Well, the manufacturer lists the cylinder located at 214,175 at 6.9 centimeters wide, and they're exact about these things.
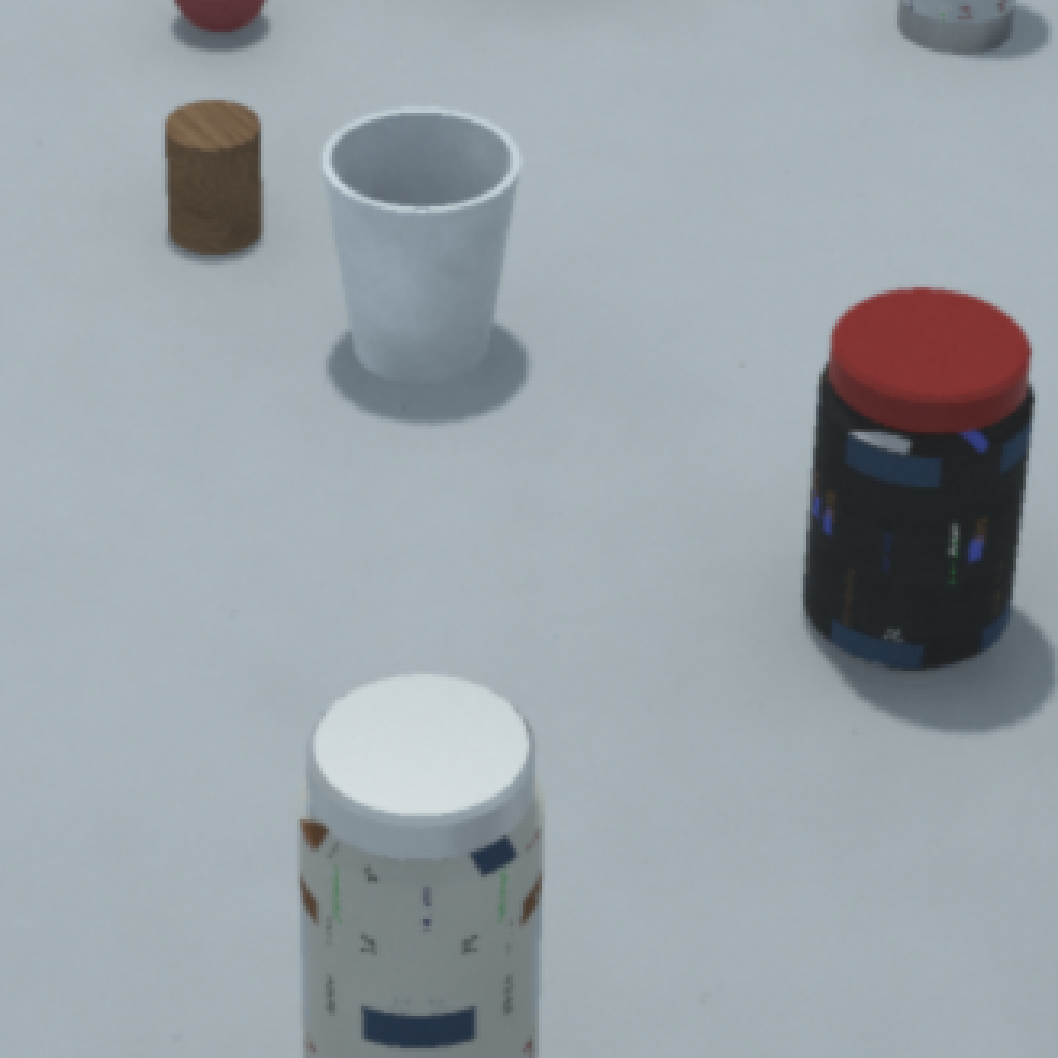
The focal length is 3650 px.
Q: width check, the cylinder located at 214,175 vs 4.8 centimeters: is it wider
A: Yes.
